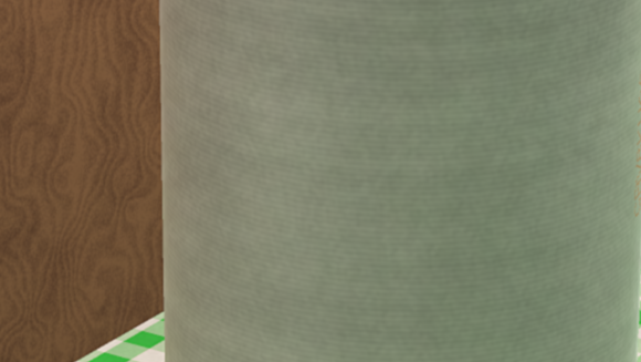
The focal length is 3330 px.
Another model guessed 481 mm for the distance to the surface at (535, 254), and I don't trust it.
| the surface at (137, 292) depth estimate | 914 mm. |
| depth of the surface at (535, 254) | 346 mm. |
